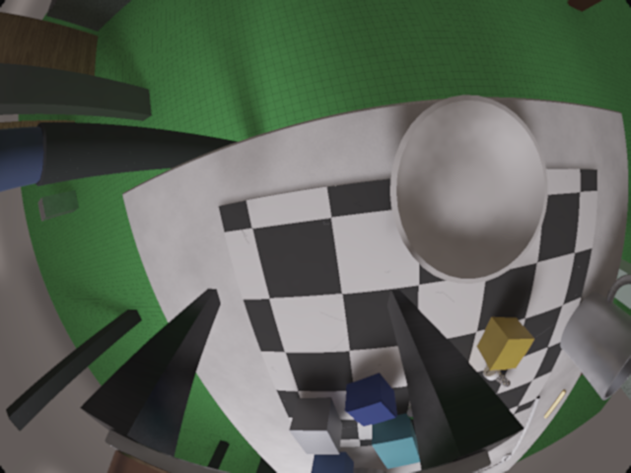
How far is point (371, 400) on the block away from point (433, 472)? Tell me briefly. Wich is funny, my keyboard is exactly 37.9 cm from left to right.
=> Looks like 12.8 cm.
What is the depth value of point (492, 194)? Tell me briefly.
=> Maybe 12.2 cm.
